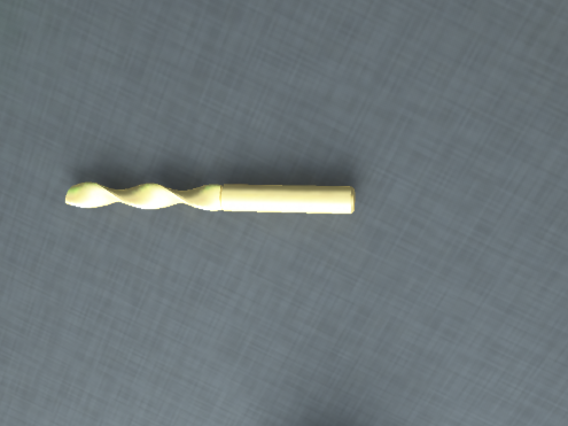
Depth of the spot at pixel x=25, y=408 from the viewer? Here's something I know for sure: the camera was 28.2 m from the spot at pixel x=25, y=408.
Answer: About 28.2 cm, going by the photo. Is 28.2 m a typo?
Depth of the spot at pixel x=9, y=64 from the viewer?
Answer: 23.1 cm
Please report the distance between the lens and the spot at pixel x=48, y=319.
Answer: 26.5 cm
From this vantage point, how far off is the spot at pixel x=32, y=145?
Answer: 24 cm
